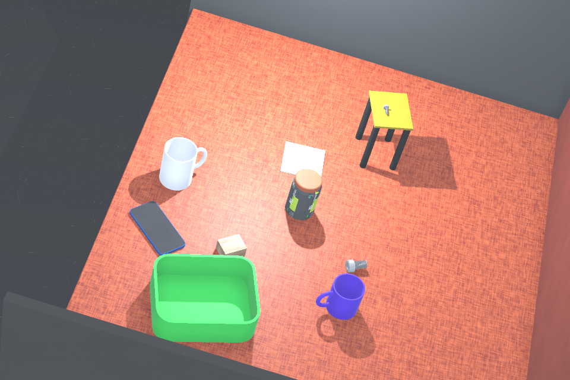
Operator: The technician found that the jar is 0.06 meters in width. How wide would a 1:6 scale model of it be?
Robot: 0.01 meters
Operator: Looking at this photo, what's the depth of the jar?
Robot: 2.69 meters
